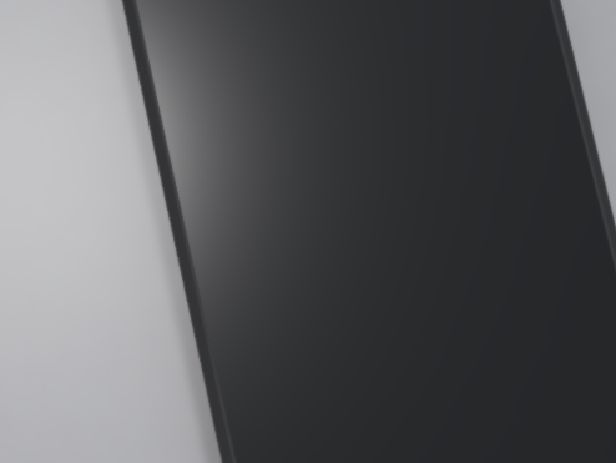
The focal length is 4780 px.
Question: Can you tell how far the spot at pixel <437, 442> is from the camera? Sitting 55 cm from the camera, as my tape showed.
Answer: 55 cm from the camera.

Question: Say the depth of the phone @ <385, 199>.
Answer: The camera is 55.8 cm from the phone @ <385, 199>.

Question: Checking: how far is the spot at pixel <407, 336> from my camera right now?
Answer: 55.4 cm from the camera.

